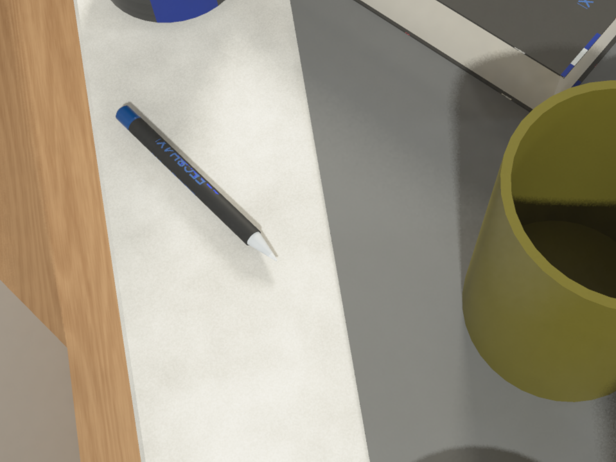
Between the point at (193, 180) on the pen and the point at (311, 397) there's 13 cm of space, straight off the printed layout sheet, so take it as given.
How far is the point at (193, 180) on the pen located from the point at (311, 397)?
13 cm
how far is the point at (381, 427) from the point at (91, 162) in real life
148 cm
